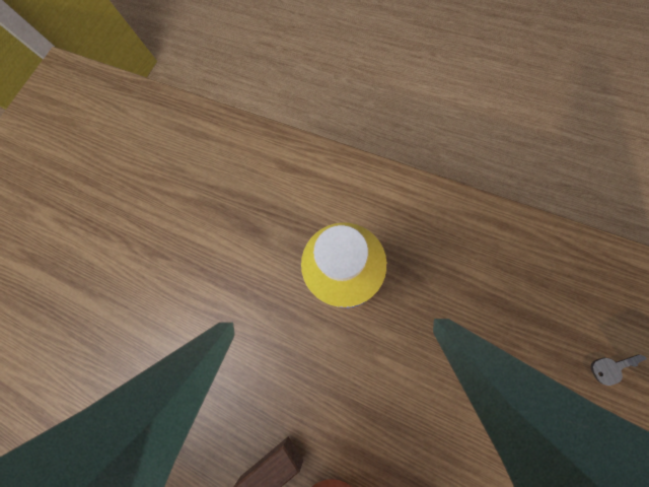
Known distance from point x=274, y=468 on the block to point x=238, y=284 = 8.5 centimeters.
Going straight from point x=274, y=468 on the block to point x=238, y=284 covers 8.5 centimeters.
